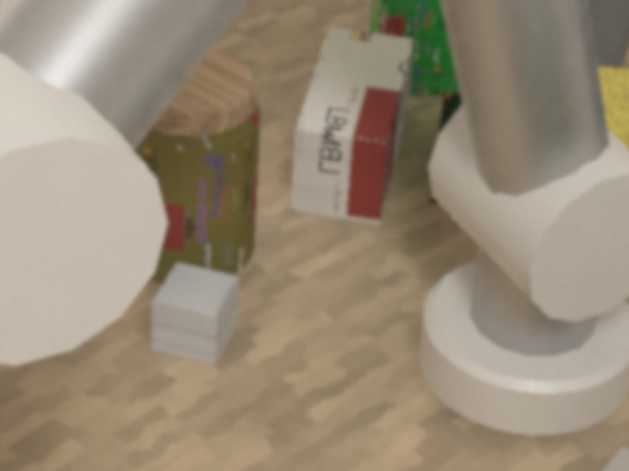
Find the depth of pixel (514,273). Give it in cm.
93 cm
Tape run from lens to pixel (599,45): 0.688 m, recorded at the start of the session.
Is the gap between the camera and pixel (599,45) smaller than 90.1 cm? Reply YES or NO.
YES
